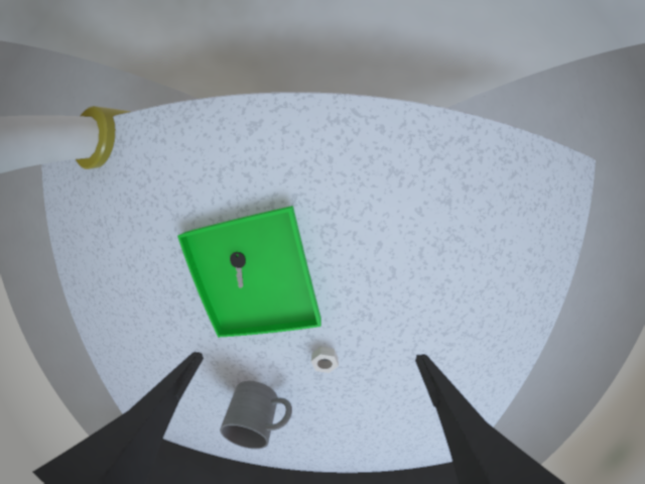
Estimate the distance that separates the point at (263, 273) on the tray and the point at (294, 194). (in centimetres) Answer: 9.9 centimetres
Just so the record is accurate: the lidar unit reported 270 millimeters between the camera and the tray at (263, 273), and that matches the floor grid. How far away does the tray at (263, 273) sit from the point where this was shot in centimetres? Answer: 27 centimetres
